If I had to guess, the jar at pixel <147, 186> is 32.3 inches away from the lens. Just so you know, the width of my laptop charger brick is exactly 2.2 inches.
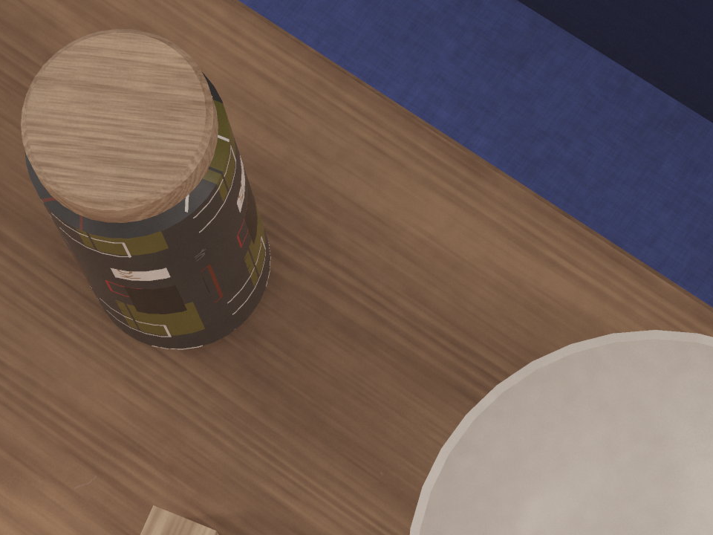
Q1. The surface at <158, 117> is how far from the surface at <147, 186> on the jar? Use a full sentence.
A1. The 3D distance between the surface at <147, 186> on the jar and the surface at <158, 117> comes to 0.8 inches.

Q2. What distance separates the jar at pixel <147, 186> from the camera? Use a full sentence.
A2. The range from the camera to the jar at pixel <147, 186> is 28.9 inches.

